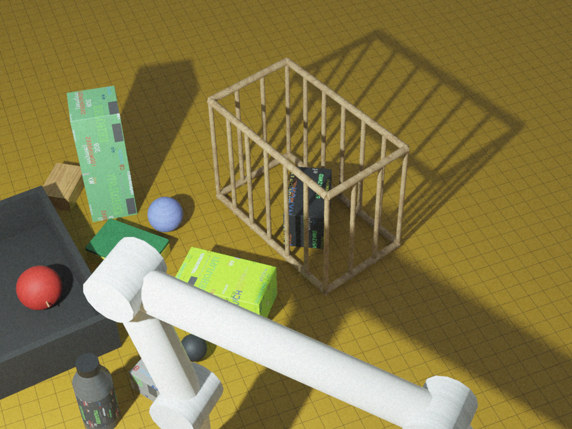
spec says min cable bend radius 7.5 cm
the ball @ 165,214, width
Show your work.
Depth ≈ 158.0 cm
Endpoints: (147, 214), (182, 214)
Size in the image = 182 − 147 = 35 px
Focal length ≈ 1000 px
Real size = depth × size in the image ÷ focal length = 158.0 × 35 ÷ 1000 = 5.5 cm
